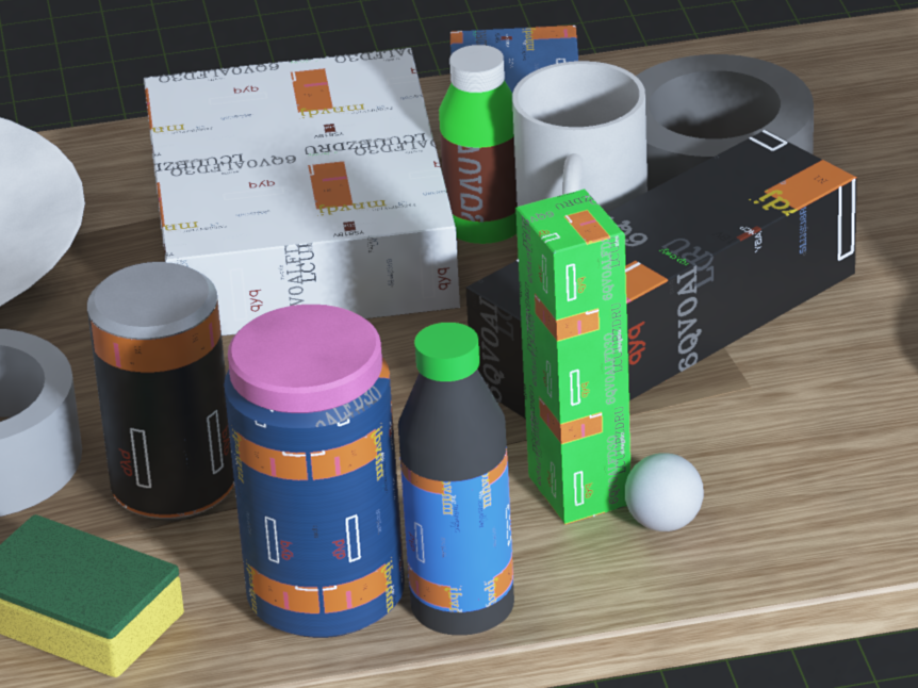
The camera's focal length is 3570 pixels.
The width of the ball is 0.04m.
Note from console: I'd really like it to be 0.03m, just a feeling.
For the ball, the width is 0.04m.
